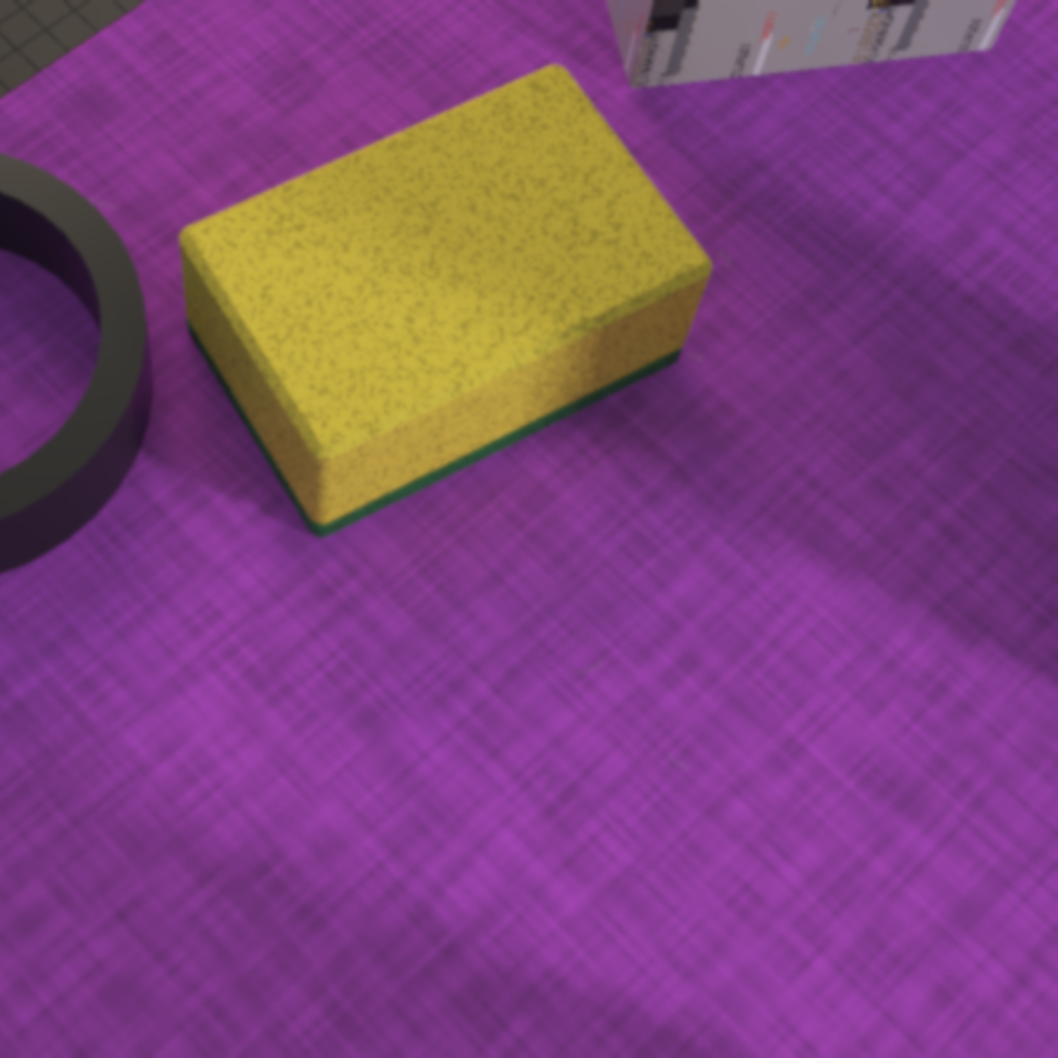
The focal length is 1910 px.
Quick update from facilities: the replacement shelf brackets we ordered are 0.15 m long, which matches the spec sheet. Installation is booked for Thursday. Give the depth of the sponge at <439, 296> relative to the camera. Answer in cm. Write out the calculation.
True span ≈ 6.9 cm
Endpoints: (373, 144), (521, 440)
Span in pixels = √((521 - 373)² + (440 - 144)²) = 331 px
Depth = focal length · true span / span in pixels = 1910 · 6.9 / 331 = 39.8 cm
